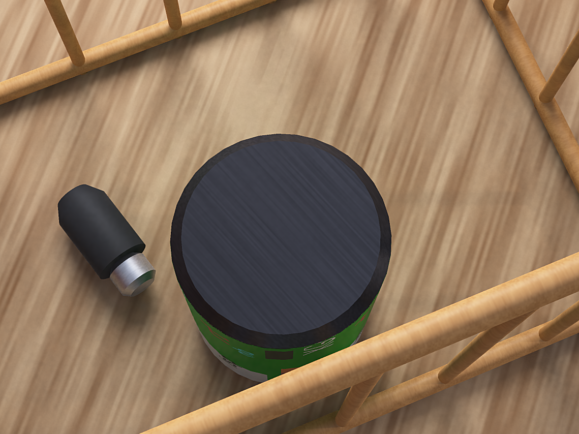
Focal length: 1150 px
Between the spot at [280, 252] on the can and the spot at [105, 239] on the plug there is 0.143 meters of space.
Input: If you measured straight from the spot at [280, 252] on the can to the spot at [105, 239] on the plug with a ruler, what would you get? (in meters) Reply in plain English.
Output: Using the given value, 0.143 metres.
